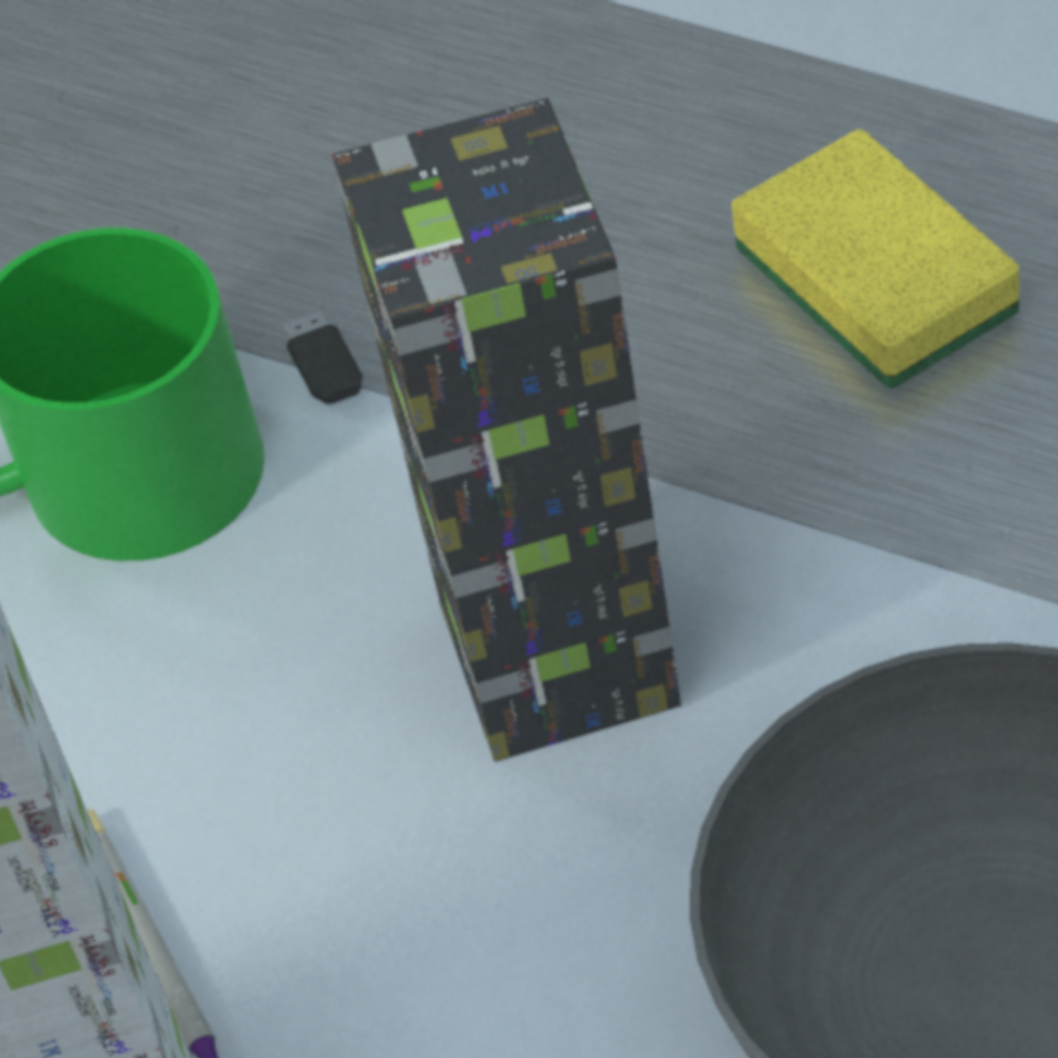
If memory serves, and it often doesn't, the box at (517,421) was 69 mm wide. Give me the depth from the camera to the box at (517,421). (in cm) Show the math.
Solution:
Actual size ≈ 6.9 cm
Edge pixels: (406, 457), (637, 402)
Size in the image = √((637 - 406)² + (457 - 402)²) = 237 px
Focal length ≈ 3170 px
Distance = focal length · actual size / size in the image = 3170 · 6.9 / 237 = 92.3 cm
